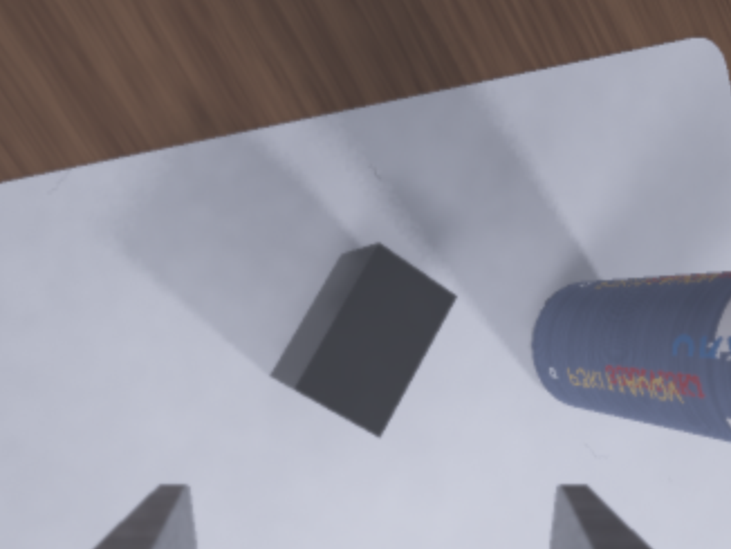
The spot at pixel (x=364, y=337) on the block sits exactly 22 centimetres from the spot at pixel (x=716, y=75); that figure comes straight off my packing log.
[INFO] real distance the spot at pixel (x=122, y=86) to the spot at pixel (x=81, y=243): 5.2 centimetres
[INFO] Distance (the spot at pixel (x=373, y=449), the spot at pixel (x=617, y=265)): 13.2 centimetres
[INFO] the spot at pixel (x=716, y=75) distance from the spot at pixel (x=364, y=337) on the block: 22 centimetres
